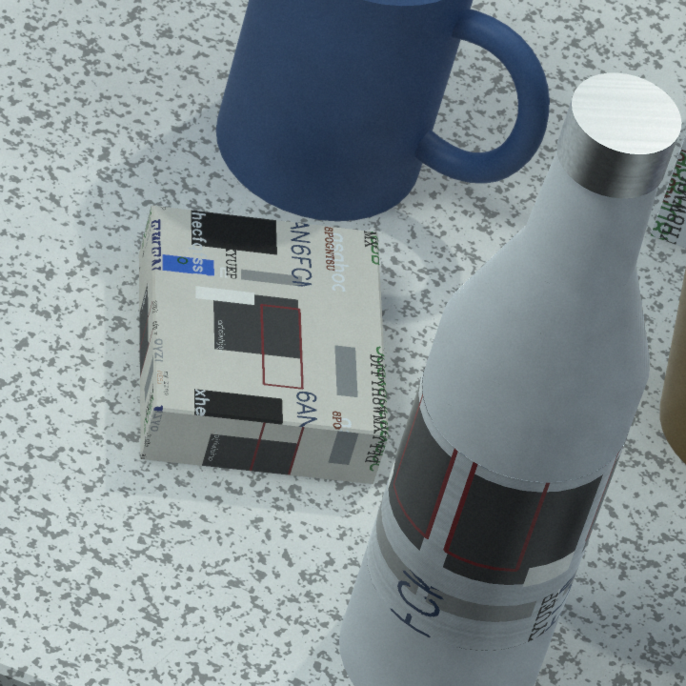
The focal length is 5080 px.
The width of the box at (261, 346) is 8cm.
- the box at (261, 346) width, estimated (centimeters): 8
